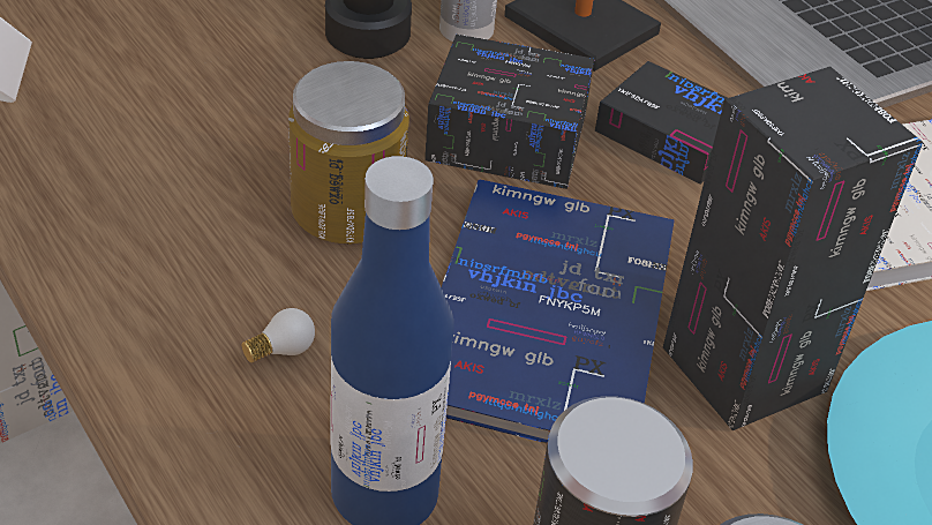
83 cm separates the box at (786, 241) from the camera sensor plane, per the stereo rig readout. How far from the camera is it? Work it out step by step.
Depth = 83.0 cm (from the question)
No estimate is needed, so the answer is 83.0 cm.
